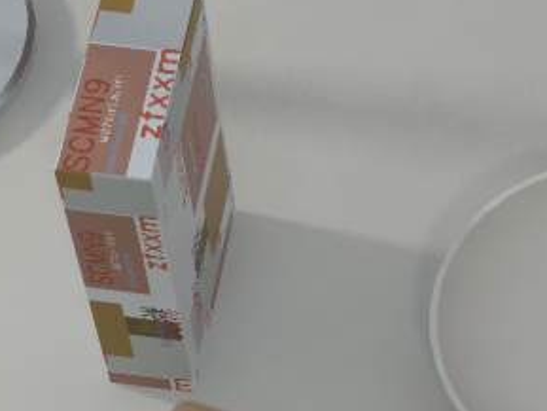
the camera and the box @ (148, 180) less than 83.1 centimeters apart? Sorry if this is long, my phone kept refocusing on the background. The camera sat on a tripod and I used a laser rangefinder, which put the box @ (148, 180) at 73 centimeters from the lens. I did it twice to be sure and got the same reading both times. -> Yep.
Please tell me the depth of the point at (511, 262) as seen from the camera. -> 85.1 centimeters.
